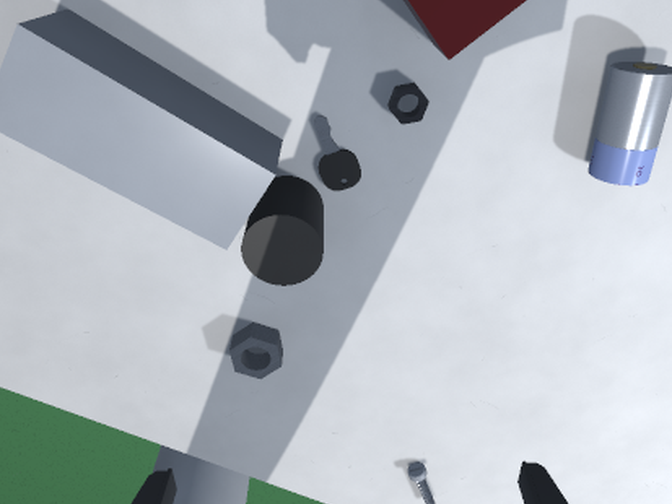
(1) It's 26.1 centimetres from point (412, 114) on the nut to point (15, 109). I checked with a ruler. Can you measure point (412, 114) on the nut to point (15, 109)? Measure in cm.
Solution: 26.1cm
